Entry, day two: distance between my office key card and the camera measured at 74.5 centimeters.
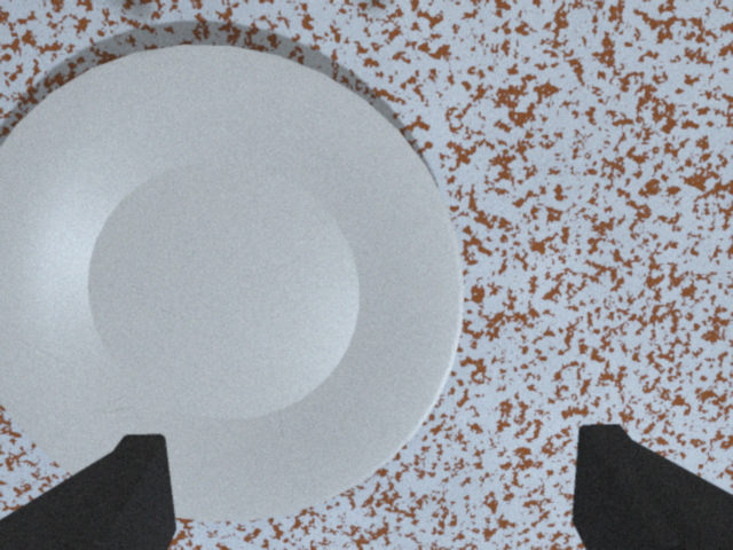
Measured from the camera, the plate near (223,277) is 29.5 centimeters away.
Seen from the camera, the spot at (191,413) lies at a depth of 31.2 centimeters.
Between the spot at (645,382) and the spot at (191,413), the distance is 23.9 centimeters.
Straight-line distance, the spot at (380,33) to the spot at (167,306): 16.3 centimeters.
